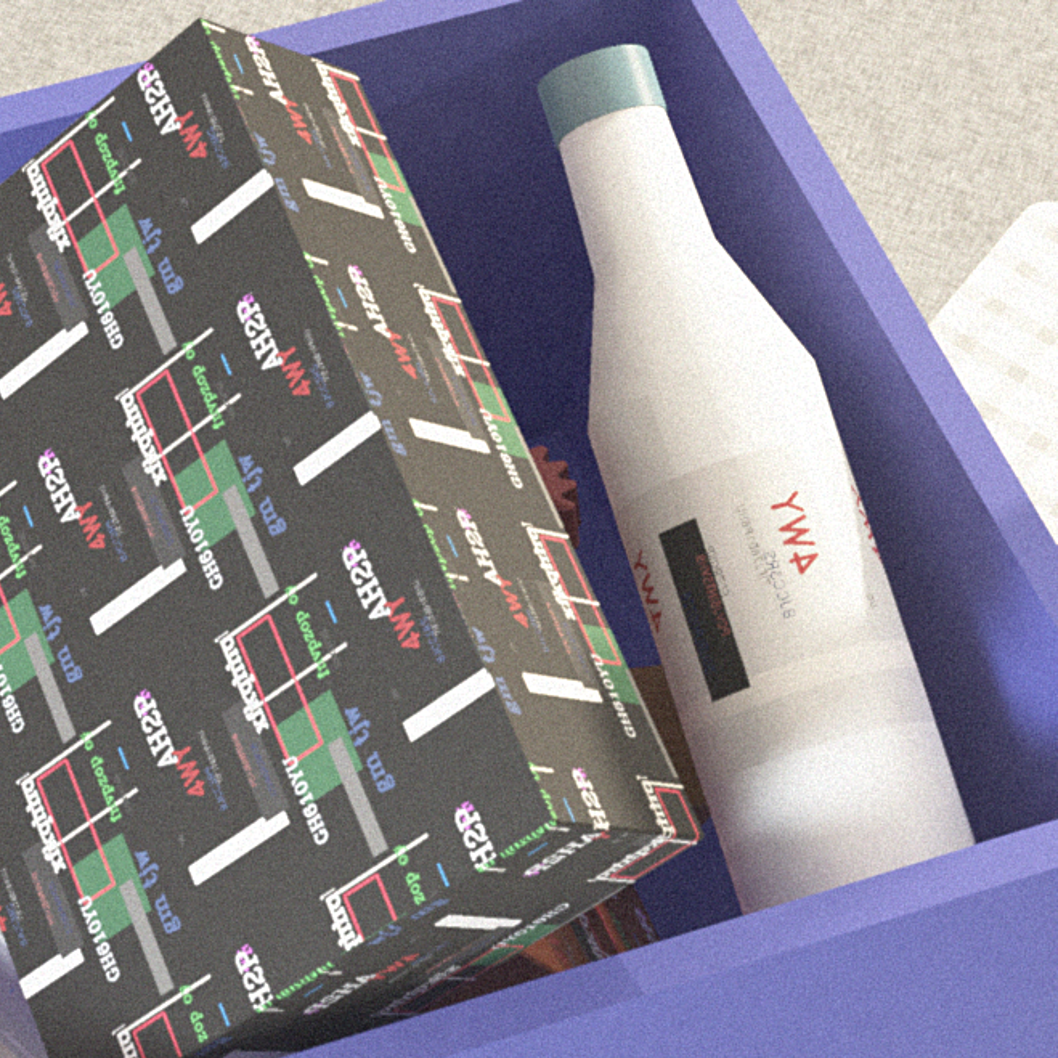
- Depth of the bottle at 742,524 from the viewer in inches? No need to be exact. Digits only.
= 37
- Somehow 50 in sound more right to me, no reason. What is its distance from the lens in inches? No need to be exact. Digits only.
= 37
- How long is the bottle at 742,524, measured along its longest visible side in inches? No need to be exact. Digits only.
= 9
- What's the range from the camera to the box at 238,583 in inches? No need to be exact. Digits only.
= 34
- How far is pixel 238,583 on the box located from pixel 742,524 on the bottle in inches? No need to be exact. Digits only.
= 6
